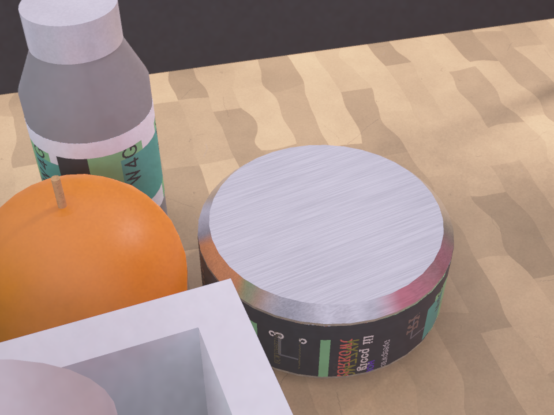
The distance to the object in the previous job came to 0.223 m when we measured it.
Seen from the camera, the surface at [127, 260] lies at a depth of 0.206 m.
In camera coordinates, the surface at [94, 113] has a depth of 0.234 m.
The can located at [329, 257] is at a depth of 0.231 m.
